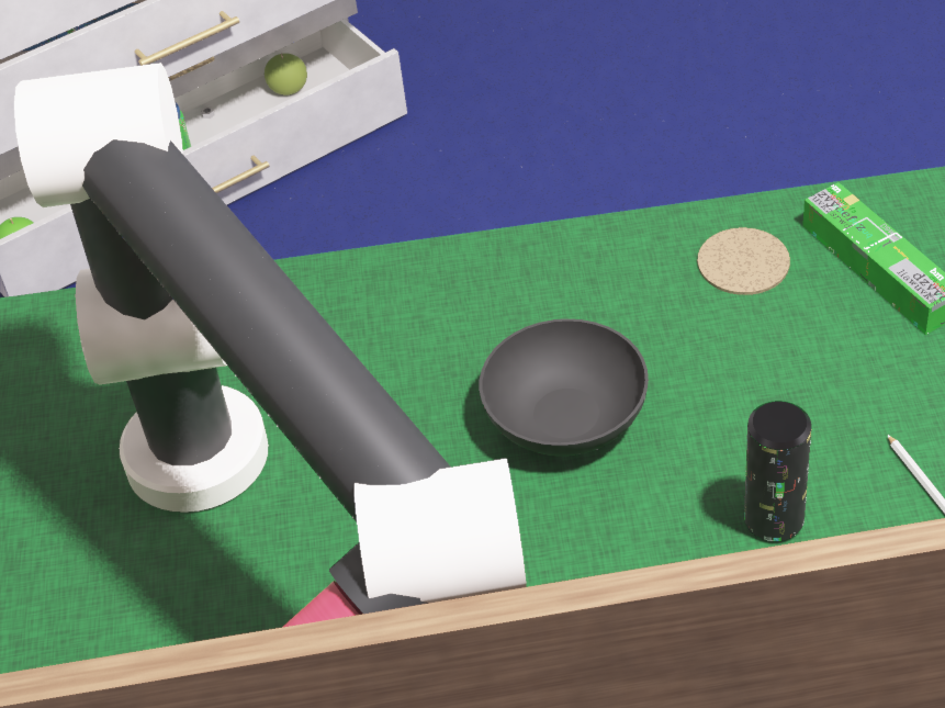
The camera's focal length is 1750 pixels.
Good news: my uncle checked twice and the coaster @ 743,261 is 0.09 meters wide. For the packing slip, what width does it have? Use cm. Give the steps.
Physical size = 9.0 cm (as stated)
So the width is 9.0 cm.
